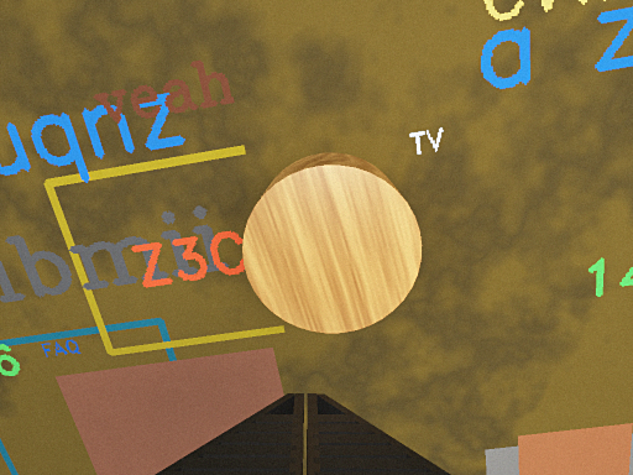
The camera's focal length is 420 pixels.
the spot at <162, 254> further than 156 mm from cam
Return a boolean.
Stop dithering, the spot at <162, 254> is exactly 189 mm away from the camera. true
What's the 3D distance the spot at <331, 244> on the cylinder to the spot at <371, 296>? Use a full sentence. A straight line from the spot at <331, 244> on the cylinder to the spot at <371, 296> would be 25 mm long.
